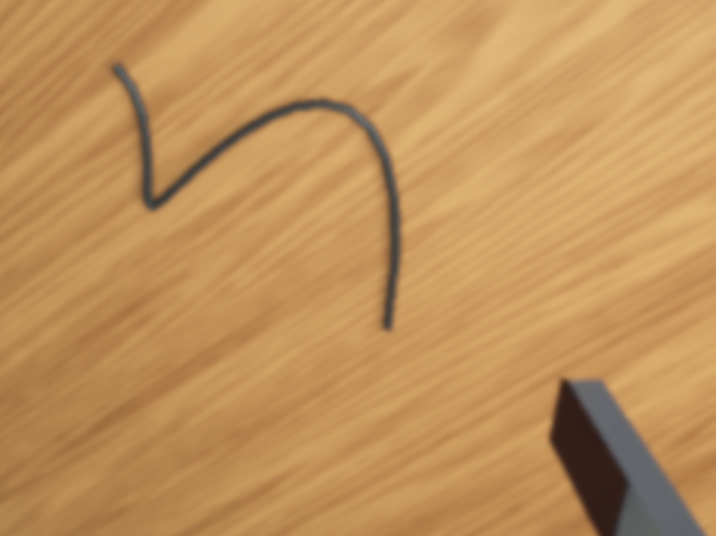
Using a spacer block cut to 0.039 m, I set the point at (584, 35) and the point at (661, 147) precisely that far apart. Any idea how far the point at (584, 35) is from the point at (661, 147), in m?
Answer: 0.039 m
